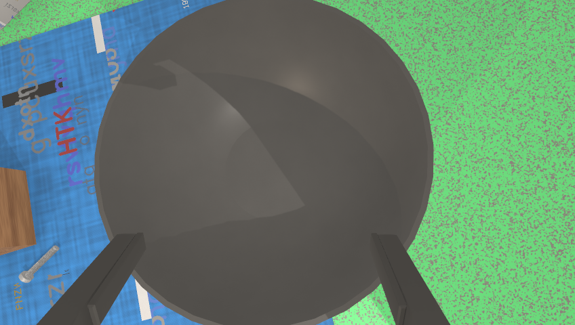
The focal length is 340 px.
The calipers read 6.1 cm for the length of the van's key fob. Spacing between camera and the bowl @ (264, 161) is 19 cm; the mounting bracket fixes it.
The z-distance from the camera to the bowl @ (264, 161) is 19 cm.
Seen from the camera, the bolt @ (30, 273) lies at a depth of 19.4 cm.
